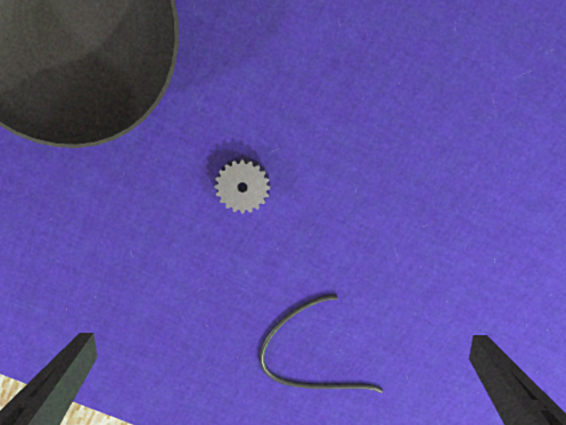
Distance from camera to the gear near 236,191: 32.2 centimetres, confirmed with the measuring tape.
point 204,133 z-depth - 31.9 centimetres.
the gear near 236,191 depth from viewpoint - 32.2 centimetres.
